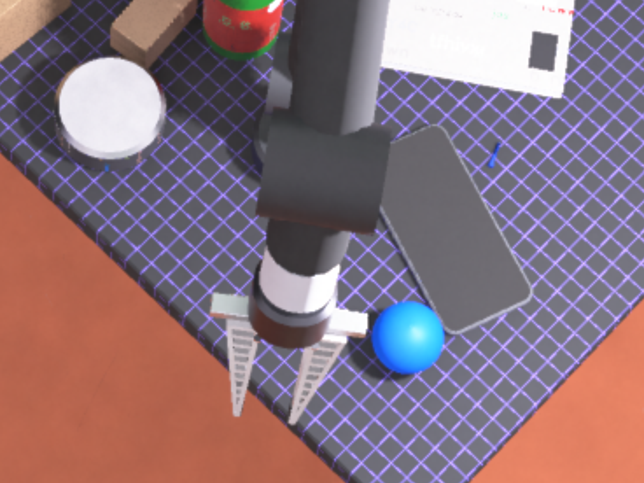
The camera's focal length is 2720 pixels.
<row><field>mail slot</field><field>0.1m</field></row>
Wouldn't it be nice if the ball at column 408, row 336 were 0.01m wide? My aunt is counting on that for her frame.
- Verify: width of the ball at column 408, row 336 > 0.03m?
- yes
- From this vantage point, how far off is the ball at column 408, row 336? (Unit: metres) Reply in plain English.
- Somewhere near 1.97m.
